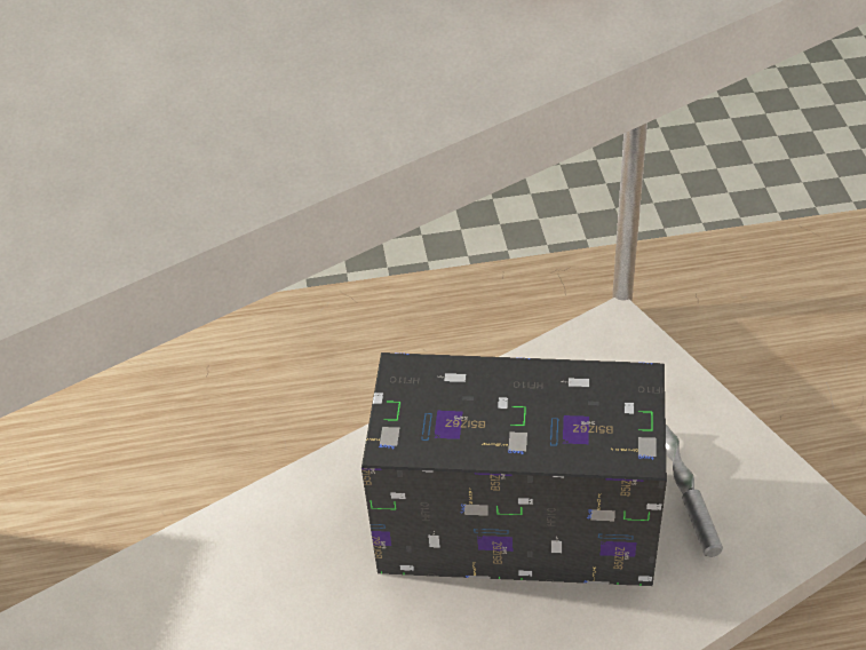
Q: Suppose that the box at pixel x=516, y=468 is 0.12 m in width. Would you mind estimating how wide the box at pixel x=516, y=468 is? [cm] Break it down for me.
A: Real size: about 12.0 cm, as given
No estimate is needed, so the answer is 12.0 cm.
